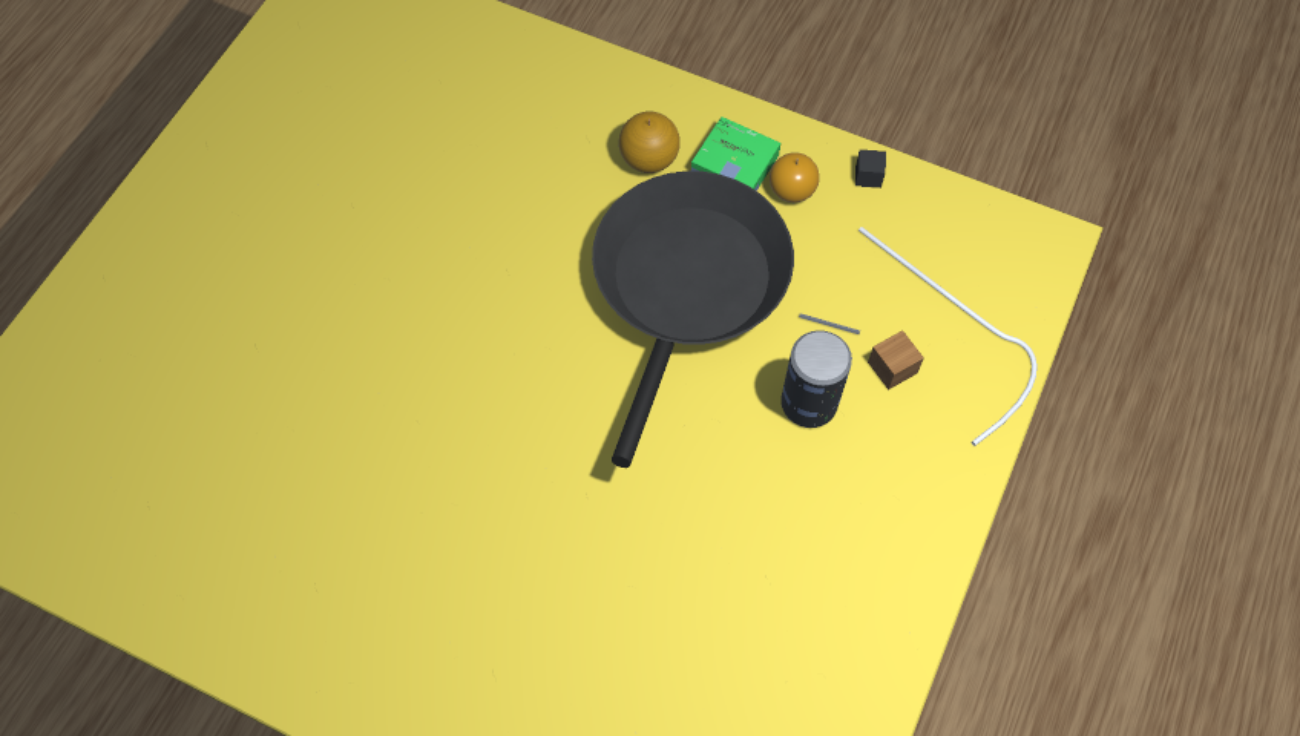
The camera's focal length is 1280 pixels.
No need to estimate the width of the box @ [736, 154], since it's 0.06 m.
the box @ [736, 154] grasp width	0.06 m
